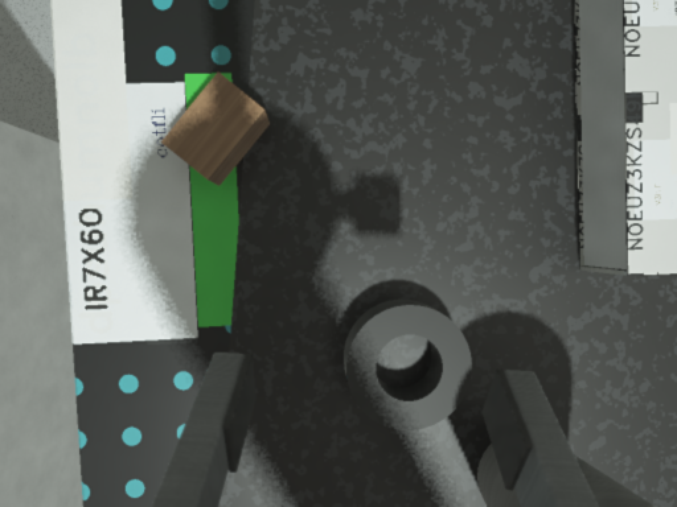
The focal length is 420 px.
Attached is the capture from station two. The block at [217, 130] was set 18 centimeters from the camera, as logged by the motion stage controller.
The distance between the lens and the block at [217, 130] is 18 centimeters.
